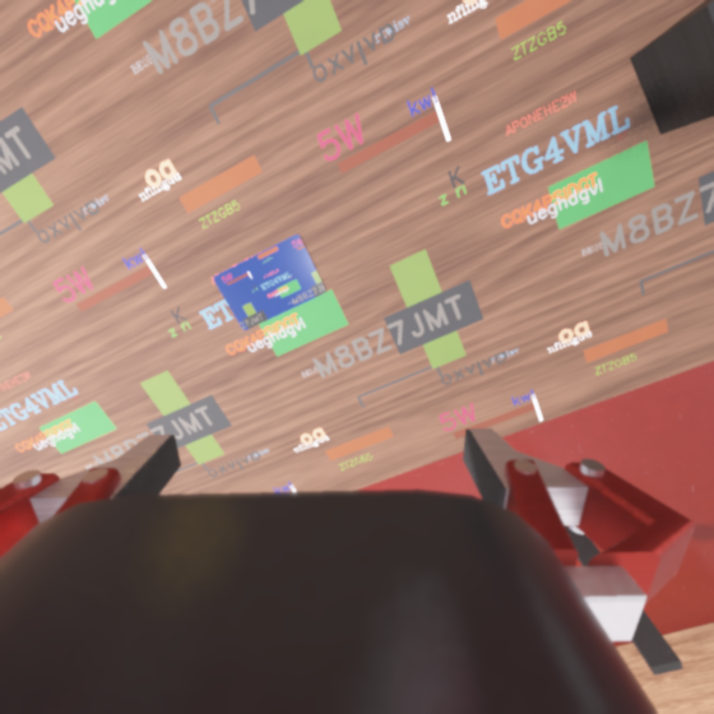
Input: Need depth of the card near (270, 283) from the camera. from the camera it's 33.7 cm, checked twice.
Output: 33.7 cm from the camera.
